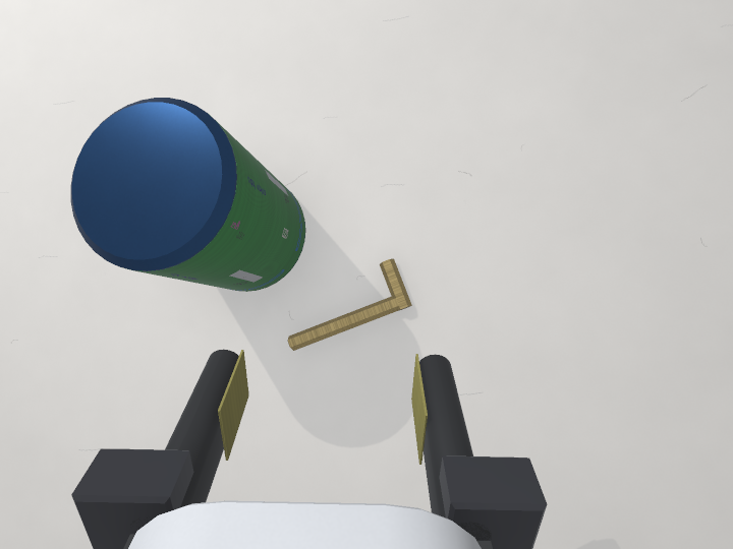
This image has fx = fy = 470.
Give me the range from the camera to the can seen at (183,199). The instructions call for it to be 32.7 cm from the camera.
18.4 cm
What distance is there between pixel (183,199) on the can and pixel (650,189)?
24.7 cm
